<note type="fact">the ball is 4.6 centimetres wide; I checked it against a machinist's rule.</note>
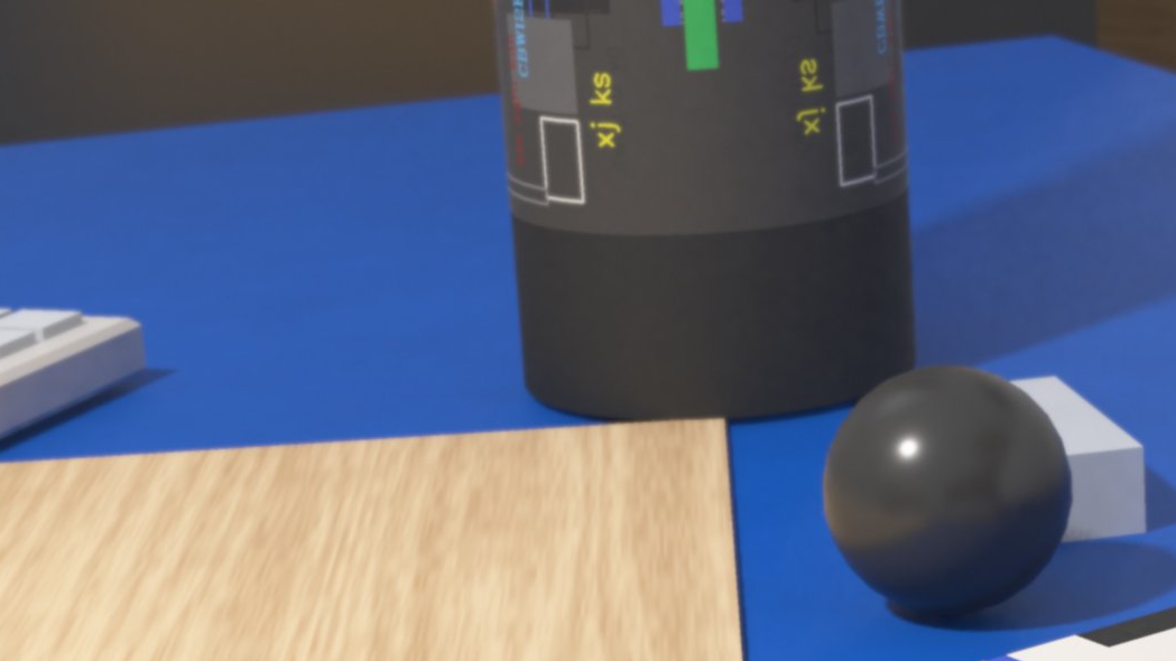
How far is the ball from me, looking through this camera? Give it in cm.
60.2 centimetres

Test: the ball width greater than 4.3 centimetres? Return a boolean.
true

